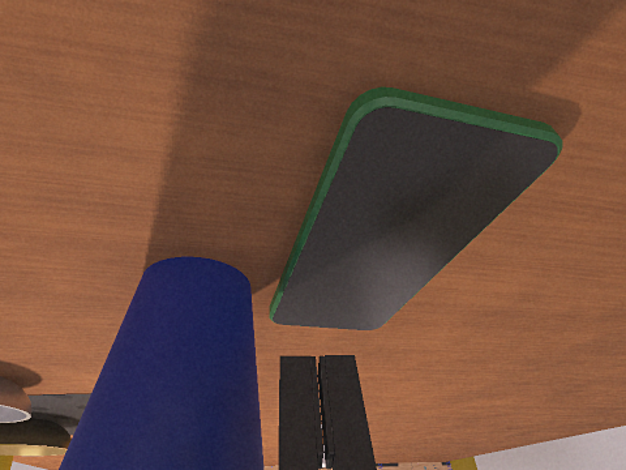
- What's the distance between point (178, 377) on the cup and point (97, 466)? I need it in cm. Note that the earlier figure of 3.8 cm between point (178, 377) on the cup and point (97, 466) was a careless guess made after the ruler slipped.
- 3.1 cm.
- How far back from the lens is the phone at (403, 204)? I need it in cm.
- 12.1 cm.
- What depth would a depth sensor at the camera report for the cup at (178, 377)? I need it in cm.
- 11.5 cm.
